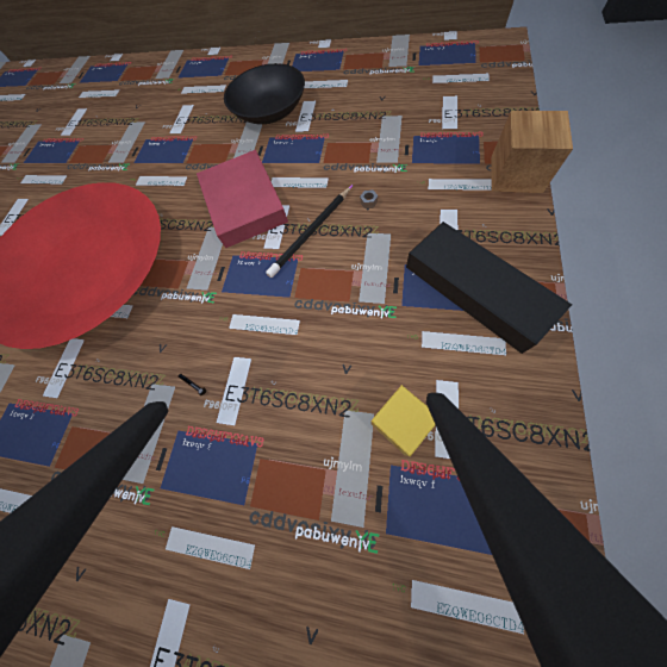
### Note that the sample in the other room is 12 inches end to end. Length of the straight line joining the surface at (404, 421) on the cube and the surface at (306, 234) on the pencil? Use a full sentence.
The direct distance between the surface at (404, 421) on the cube and the surface at (306, 234) on the pencil works out to 7.9 inches.

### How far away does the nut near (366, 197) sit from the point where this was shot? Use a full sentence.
The nut near (366, 197) is at a depth of 12.1 inches.

